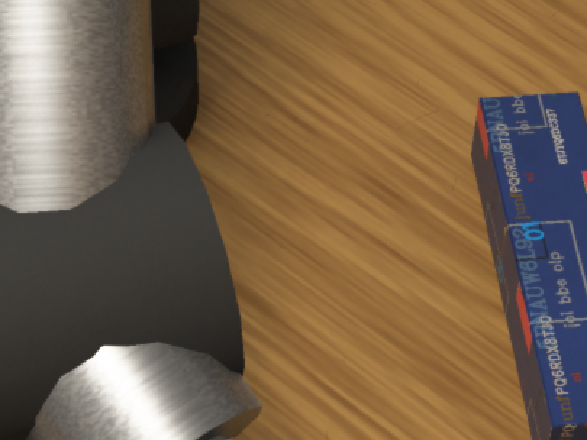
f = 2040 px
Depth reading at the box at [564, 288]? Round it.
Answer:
Approximately 0.85 meters
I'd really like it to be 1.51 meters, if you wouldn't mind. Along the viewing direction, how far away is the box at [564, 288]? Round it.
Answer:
Approximately 0.85 meters
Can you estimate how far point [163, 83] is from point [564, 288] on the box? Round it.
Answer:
Approximately 0.21 meters
